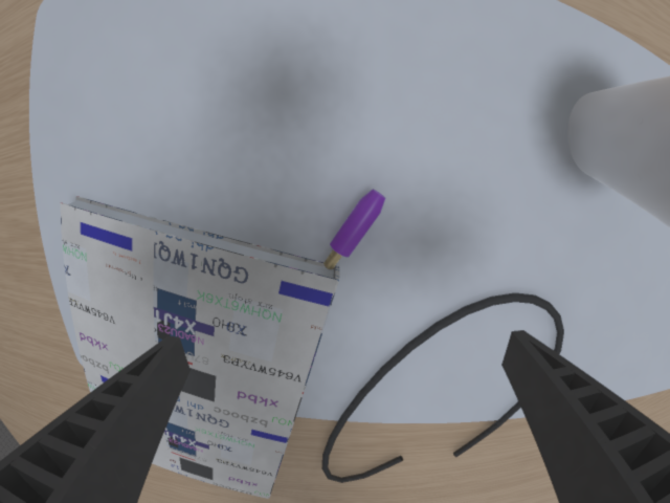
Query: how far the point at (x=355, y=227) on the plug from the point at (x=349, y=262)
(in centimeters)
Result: 2.5
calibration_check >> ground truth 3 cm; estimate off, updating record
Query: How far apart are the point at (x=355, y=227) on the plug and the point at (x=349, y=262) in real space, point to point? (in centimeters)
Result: 3
